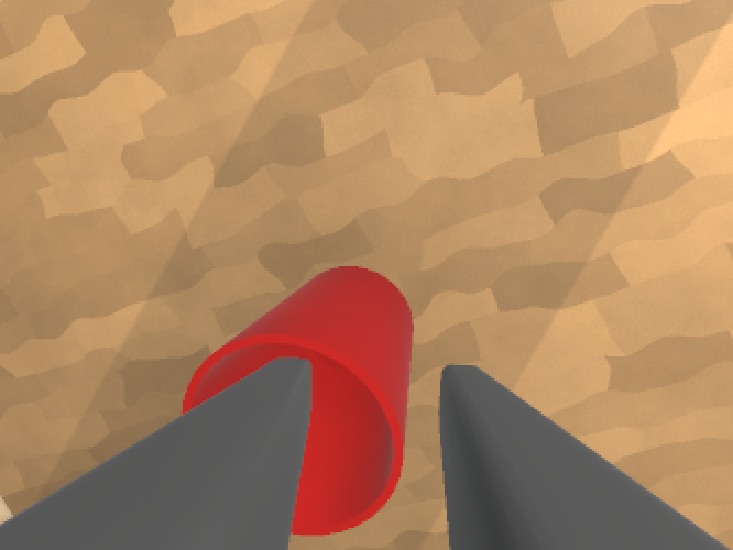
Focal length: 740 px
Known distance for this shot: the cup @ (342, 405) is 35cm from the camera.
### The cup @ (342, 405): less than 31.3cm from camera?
no

